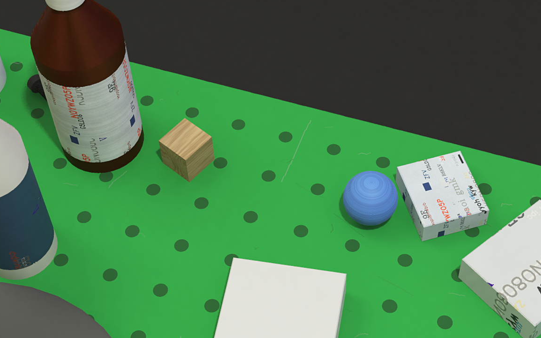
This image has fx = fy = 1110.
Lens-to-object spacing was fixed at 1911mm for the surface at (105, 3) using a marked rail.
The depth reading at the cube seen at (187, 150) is 890mm.
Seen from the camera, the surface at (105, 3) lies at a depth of 1911mm.
